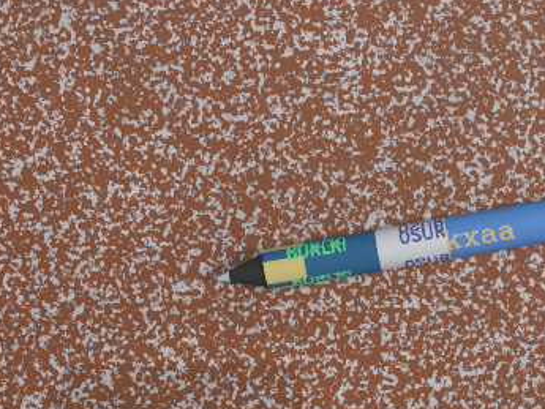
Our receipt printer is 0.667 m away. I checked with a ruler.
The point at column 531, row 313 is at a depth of 0.329 m.
